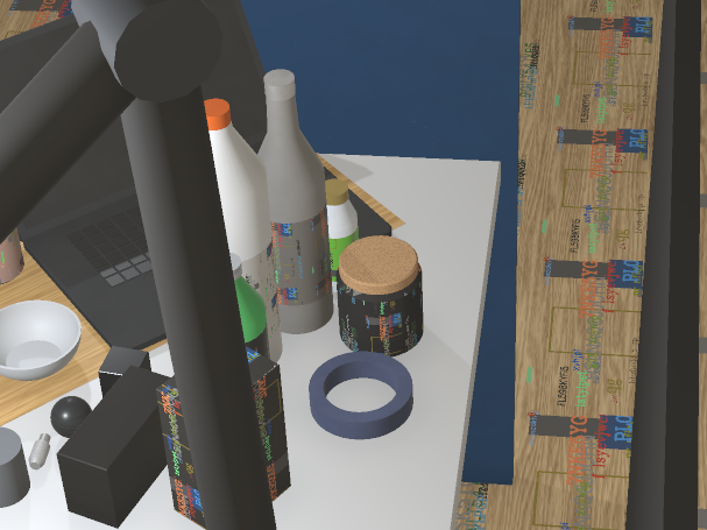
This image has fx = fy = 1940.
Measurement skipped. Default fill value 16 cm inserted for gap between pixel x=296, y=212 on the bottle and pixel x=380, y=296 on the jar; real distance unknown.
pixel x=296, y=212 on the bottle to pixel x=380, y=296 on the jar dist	12 cm
